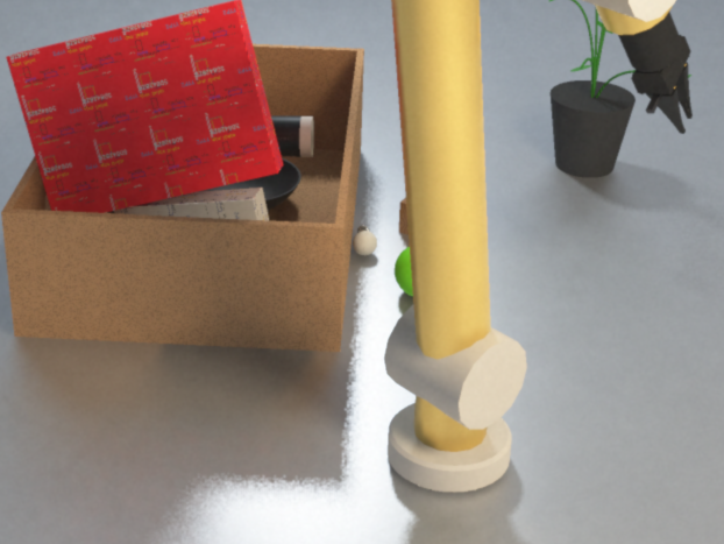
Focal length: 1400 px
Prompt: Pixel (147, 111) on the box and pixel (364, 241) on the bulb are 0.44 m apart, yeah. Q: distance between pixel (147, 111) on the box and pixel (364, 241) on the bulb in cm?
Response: 44 cm

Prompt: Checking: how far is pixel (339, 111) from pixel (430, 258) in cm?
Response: approx. 107 cm

